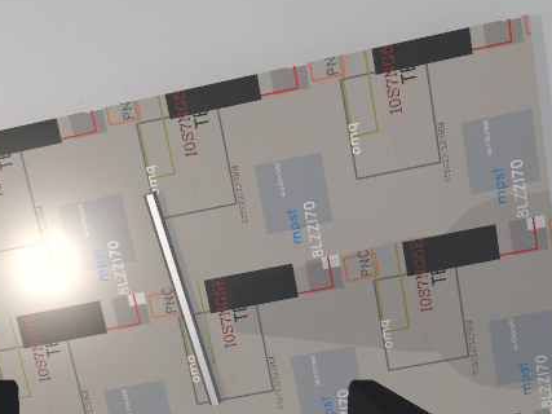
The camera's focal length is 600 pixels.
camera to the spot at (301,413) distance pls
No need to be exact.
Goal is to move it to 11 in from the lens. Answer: 8 in
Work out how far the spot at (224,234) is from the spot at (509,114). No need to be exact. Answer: 4 in
